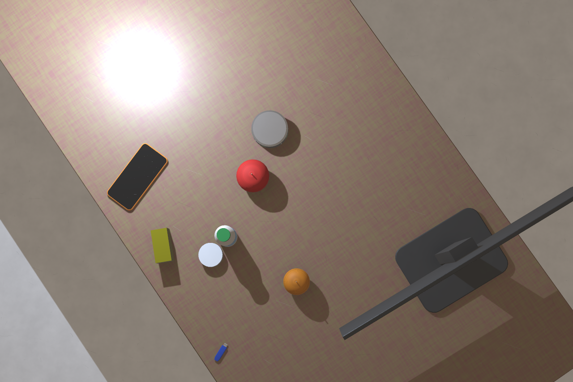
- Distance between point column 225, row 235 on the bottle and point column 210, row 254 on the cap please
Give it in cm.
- roughly 10 cm
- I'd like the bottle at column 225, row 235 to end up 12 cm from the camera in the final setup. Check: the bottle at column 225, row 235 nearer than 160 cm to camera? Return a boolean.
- False
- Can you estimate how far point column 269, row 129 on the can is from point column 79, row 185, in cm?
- Just about 93 cm.
